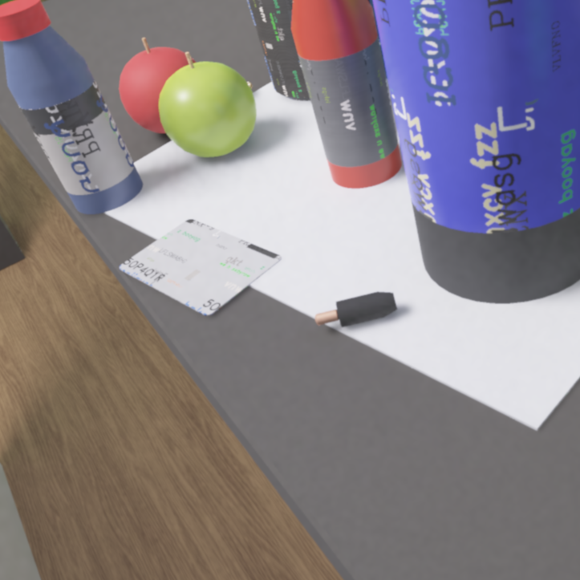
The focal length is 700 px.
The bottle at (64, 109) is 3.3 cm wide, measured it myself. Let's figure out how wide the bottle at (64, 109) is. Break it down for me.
Actual span = 3.3 cm (given)
Answer: 3.3 cm
